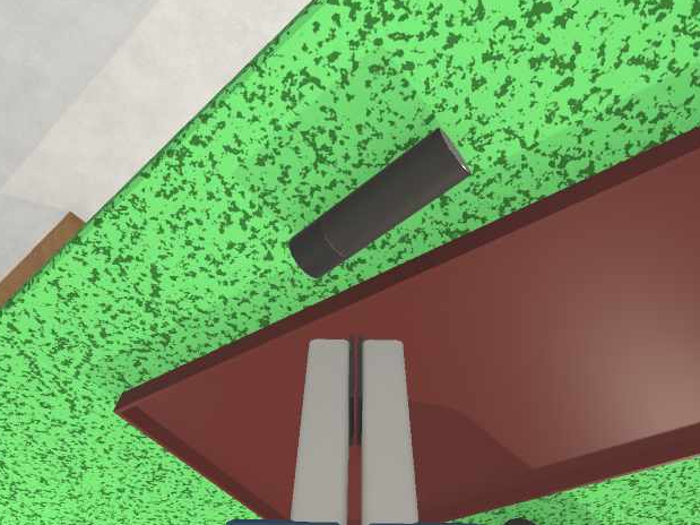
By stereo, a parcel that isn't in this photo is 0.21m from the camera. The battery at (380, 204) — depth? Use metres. Estimated at 0.15m.
